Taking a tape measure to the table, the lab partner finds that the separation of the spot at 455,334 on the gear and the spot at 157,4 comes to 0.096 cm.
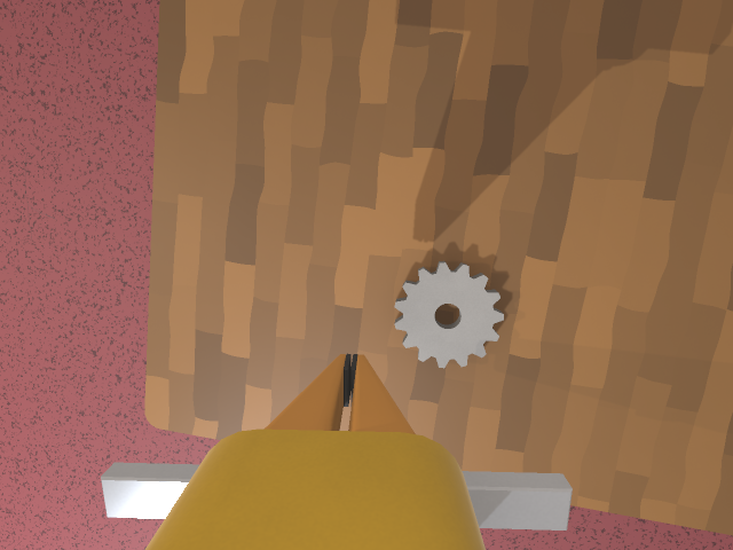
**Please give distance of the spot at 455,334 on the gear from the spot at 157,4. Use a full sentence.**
Roughly 22.9 cm. The 0.096 cm figure must have the wrong number or unit.

